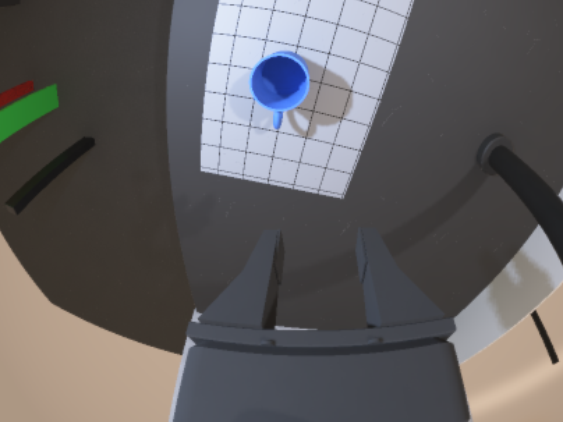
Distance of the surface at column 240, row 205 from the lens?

approximately 20.1 in

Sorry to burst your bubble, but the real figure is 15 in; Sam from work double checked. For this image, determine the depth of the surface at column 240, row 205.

15 in

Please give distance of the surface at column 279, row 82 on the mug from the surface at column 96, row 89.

approximately 43.1 in

